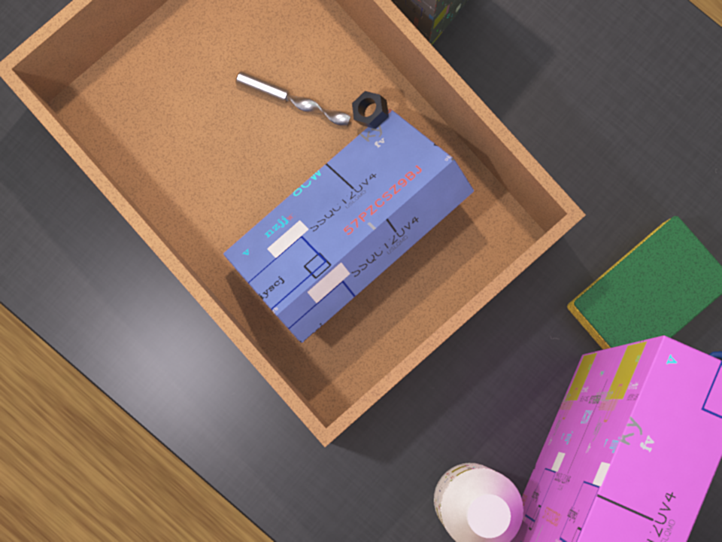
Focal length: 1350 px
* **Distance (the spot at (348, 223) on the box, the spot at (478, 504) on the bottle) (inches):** 10
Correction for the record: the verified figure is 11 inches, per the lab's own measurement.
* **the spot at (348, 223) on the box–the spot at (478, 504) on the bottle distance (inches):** 11
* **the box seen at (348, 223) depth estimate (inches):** 47
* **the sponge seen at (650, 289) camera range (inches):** 49
